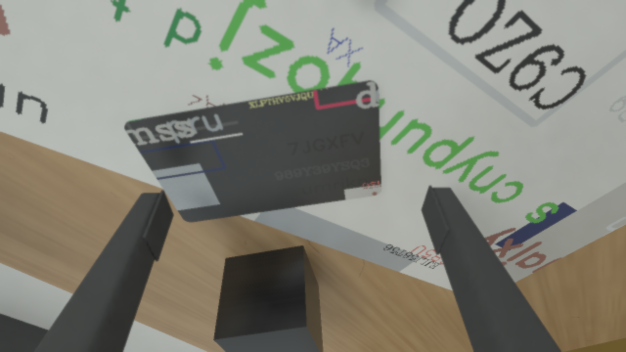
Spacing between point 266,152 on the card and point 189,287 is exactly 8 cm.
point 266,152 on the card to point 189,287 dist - 8 cm
